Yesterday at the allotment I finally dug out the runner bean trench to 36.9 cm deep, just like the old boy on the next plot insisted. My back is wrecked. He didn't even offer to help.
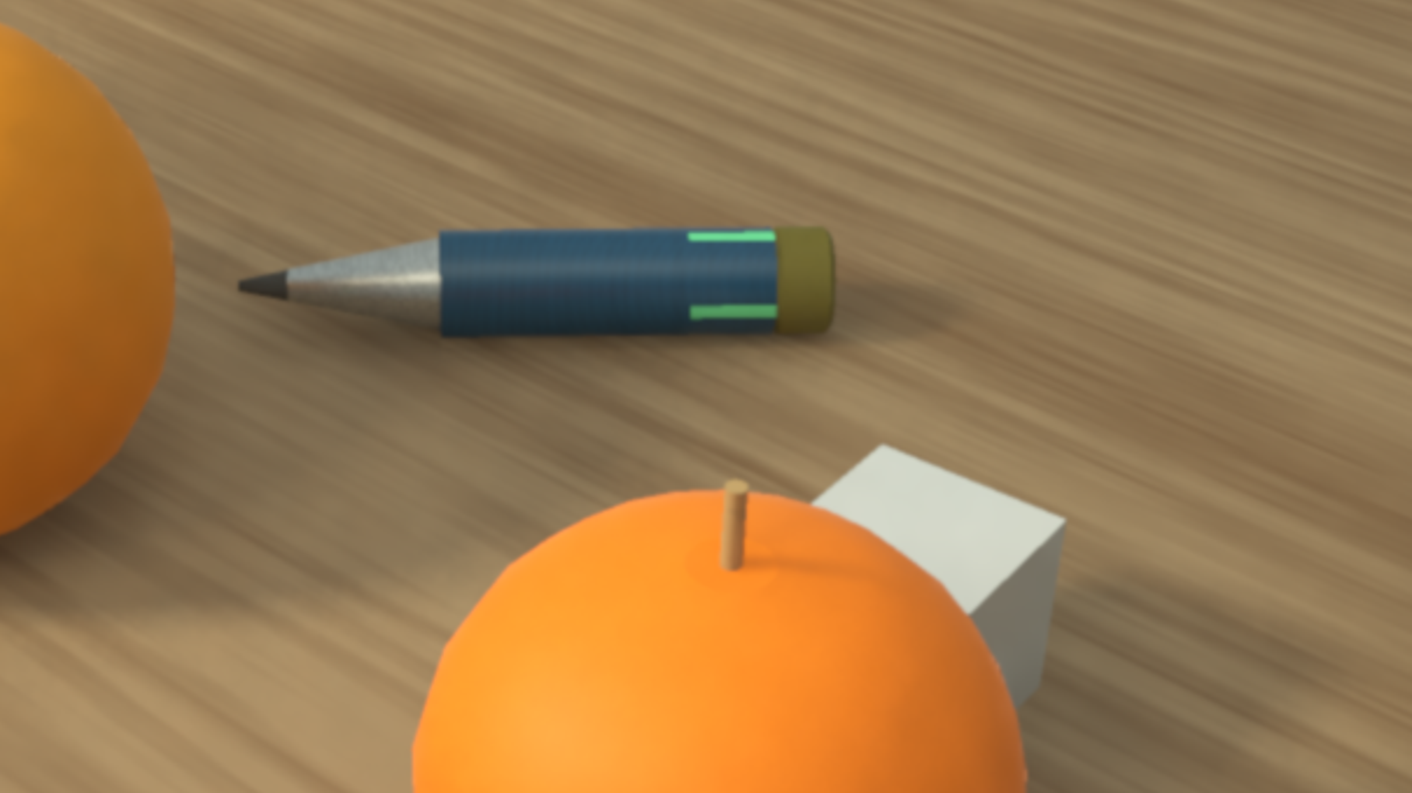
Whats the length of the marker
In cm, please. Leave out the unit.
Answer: 10
